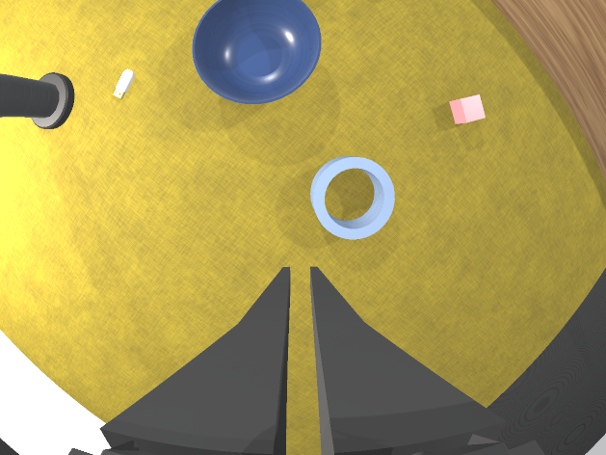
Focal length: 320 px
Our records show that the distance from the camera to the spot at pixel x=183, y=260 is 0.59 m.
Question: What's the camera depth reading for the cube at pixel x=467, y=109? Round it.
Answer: 0.5 m

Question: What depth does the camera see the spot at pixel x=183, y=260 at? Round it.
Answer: 0.59 m

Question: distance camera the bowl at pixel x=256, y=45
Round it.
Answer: 0.5 m

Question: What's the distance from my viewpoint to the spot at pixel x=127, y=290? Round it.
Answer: 0.6 m

